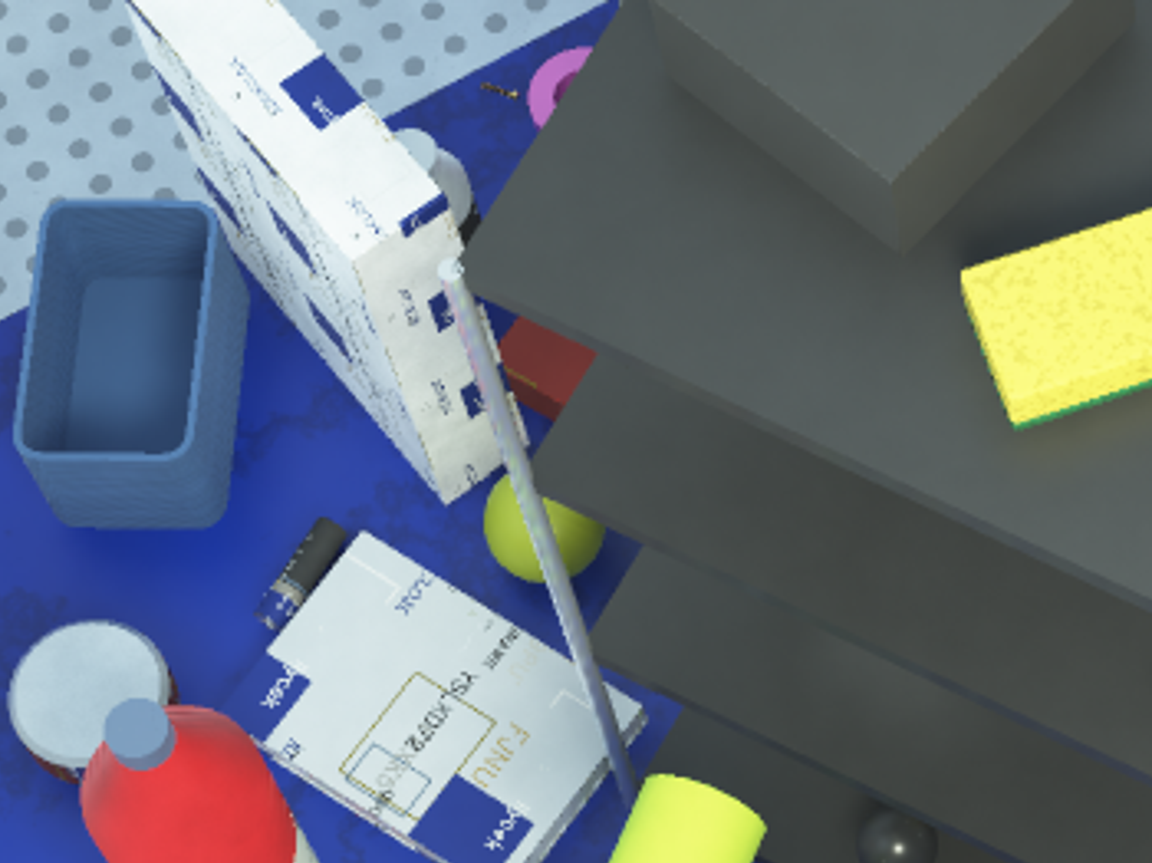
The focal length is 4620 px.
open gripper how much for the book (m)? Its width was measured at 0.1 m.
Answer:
0.1 m
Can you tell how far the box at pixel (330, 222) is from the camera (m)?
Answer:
1.74 m
